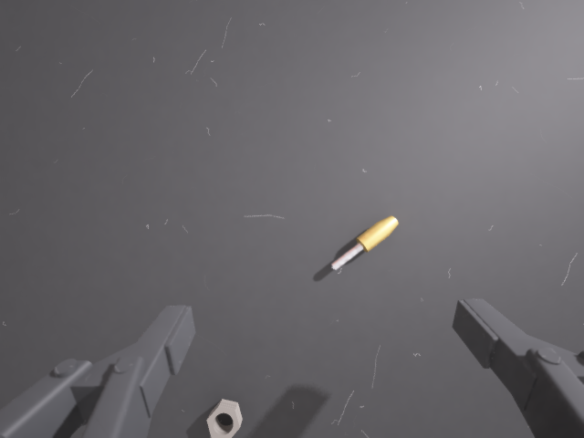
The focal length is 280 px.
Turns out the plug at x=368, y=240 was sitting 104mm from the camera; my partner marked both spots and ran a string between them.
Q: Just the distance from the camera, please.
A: 104mm
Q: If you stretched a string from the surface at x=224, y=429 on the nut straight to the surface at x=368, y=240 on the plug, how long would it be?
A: 85mm
